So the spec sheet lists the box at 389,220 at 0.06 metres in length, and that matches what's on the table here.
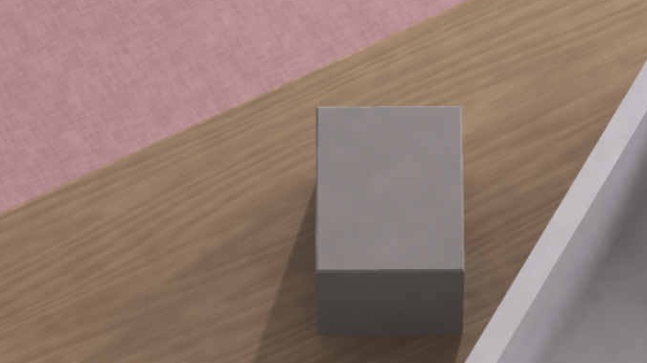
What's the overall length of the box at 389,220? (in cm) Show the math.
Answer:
Actual span ≈ 6.0 cm, as given
So the length is 6.0 cm.
